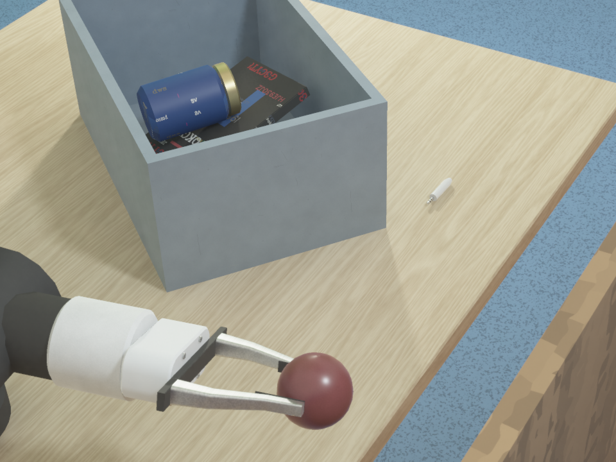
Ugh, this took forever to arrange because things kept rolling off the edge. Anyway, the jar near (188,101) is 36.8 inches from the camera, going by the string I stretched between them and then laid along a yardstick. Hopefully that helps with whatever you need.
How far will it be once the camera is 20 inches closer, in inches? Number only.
16.8
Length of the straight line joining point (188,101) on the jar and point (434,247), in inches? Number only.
9
